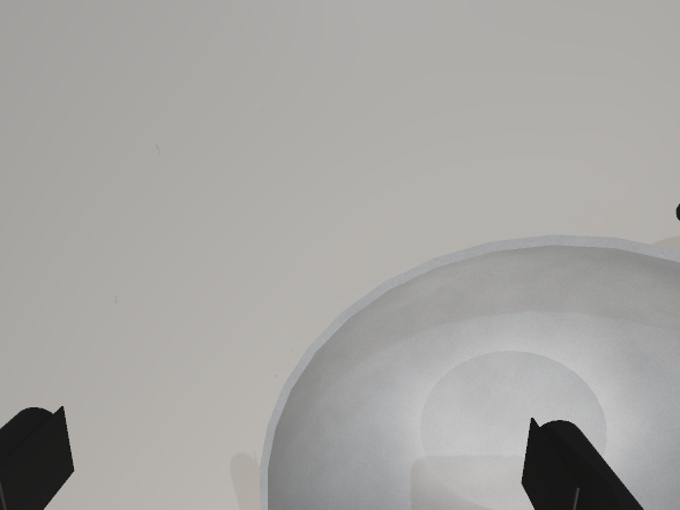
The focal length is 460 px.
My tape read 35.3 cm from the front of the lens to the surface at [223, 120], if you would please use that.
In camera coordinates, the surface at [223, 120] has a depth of 35.3 cm.
